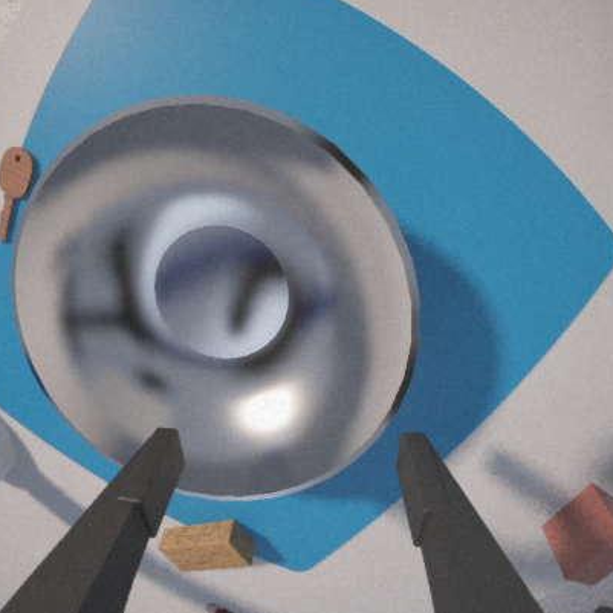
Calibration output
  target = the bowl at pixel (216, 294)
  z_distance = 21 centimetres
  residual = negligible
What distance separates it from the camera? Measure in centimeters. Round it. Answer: Using the given value, 21 centimetres.
